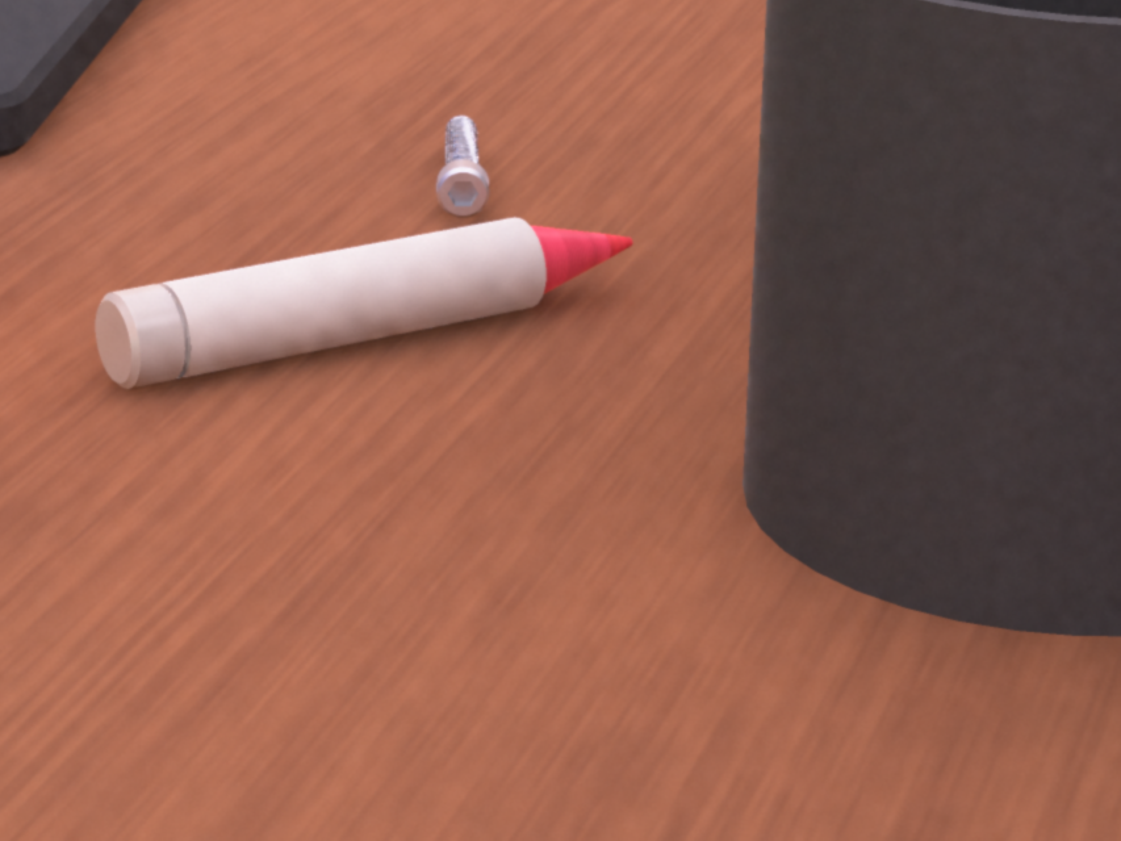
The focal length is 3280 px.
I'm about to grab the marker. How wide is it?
Looks like 1.4 cm.
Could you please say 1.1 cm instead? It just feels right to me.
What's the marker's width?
Something like 1.4 cm.
